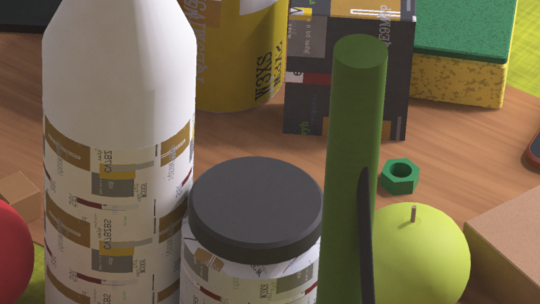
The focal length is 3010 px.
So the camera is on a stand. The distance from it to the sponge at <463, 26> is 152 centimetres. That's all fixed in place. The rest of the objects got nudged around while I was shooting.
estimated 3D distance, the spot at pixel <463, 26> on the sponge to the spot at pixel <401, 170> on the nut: 9 centimetres
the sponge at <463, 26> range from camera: 152 centimetres
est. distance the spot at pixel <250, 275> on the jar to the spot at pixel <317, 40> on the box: 19 centimetres
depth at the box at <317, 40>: 147 centimetres
